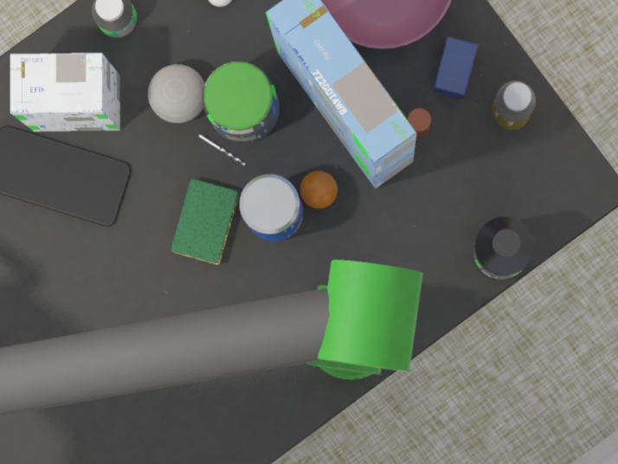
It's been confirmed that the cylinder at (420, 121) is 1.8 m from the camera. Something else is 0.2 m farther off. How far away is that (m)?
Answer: 2 m
